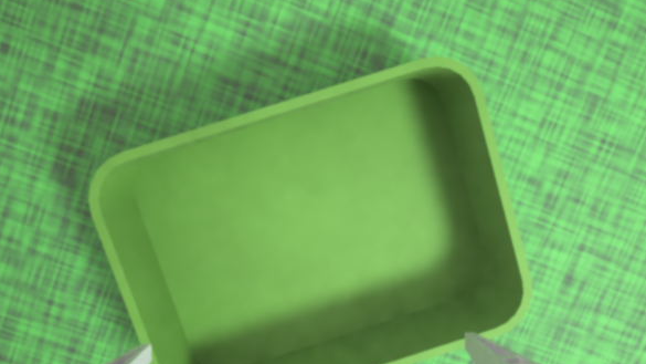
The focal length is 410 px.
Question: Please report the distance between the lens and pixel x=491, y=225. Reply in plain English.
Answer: 28.3 cm or so.

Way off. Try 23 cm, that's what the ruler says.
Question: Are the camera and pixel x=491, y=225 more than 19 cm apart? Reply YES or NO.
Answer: YES

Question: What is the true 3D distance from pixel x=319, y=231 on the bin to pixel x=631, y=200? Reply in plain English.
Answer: It comes to 19.9 cm.

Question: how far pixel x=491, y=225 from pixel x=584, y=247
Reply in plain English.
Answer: Straight line: 8 cm.

